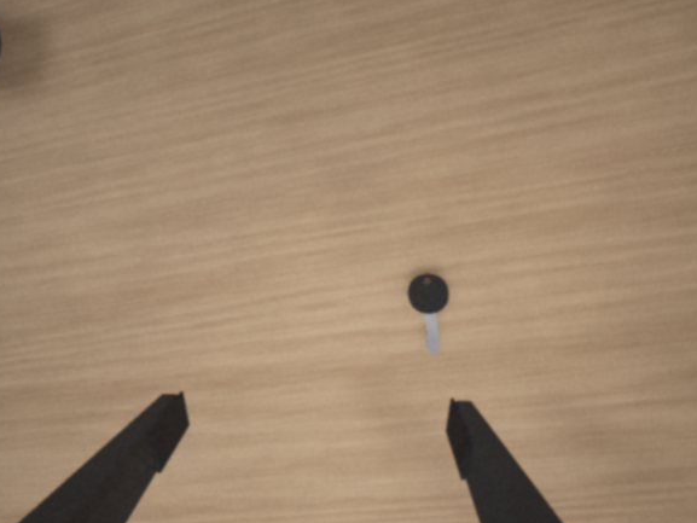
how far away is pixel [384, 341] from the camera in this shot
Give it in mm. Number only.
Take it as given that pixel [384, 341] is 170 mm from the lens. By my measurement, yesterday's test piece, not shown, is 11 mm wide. 170
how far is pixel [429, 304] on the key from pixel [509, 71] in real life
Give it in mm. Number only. 128
